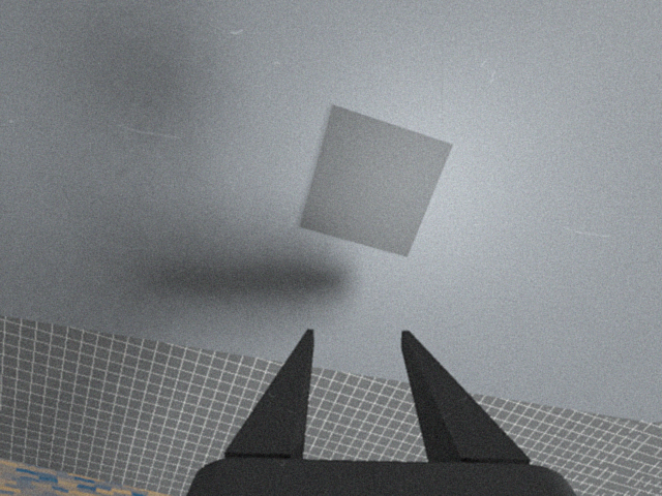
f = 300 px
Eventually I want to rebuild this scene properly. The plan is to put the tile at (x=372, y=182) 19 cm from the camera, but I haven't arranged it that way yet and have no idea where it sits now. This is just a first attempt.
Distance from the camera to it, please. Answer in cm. 19.4
